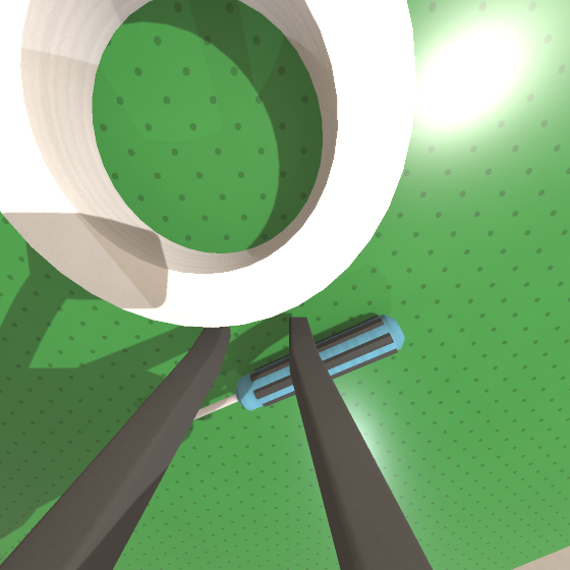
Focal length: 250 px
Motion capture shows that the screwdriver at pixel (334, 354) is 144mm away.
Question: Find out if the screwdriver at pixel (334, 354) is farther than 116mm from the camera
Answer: yes

